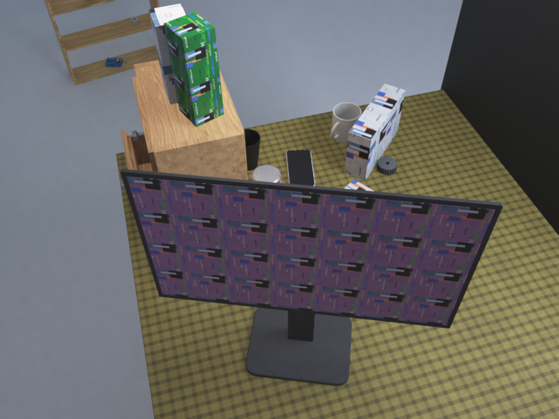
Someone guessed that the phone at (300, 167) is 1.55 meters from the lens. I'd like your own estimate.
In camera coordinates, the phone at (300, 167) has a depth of 1.582 meters.
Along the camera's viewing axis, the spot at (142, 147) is 1.54 meters out.
